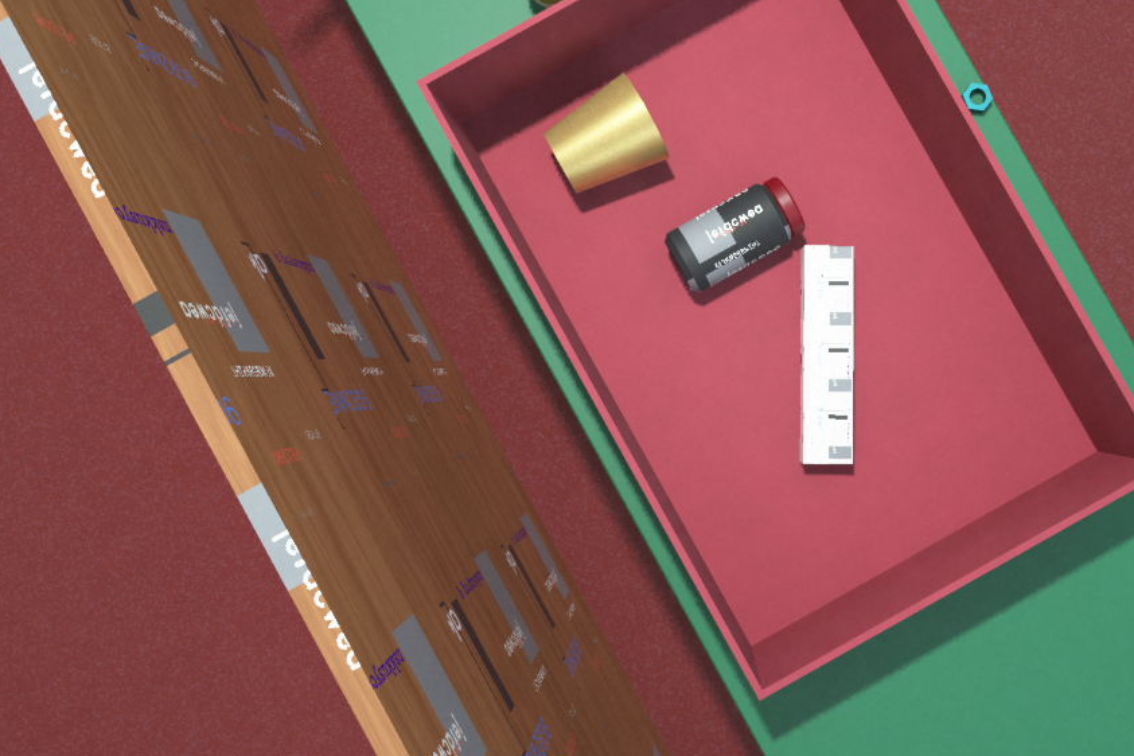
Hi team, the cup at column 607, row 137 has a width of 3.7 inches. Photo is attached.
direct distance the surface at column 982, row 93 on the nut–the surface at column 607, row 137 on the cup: 14.8 inches
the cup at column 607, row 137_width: 3.7 inches
